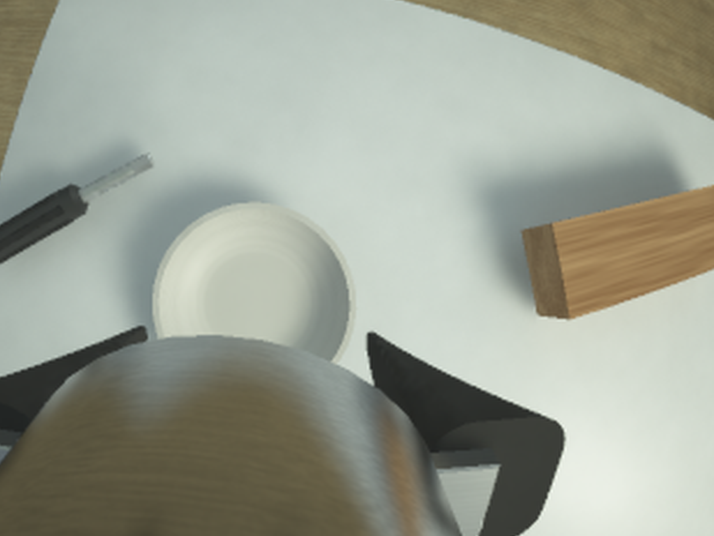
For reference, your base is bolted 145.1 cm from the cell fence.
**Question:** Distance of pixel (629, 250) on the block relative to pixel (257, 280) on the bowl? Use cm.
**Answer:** About 18.8 cm.

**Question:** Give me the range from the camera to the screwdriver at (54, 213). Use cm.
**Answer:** About 20.9 cm.

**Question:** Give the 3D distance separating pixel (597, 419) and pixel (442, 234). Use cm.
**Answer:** About 14.5 cm.

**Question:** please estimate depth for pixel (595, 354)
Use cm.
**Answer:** About 26.5 cm.

